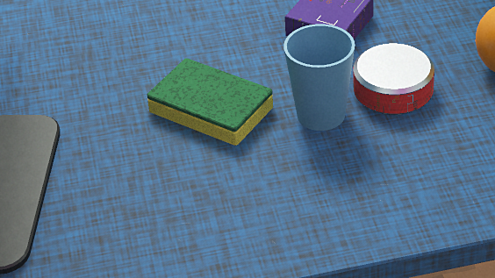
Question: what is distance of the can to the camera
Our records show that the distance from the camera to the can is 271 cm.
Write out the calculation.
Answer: Depth = 271.0 cm (given)
No estimate is needed, so the answer is 271.0 cm.
